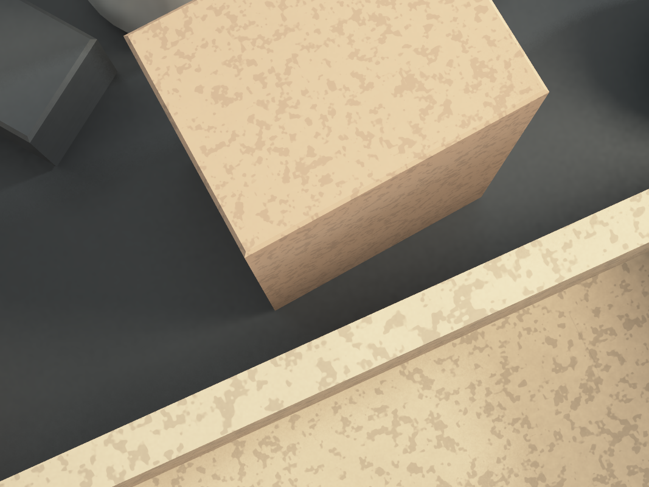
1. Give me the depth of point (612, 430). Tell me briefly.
Maybe 10.2in.
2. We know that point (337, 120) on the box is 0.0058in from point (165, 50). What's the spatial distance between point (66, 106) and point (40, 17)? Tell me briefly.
Somewhere around 1in.
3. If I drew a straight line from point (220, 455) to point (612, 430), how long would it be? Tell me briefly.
Roughly 4.3in in a straight line.
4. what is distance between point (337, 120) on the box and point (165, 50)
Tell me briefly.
That 0.0058in doesn't fit this picture. I'd estimate 1.5in.
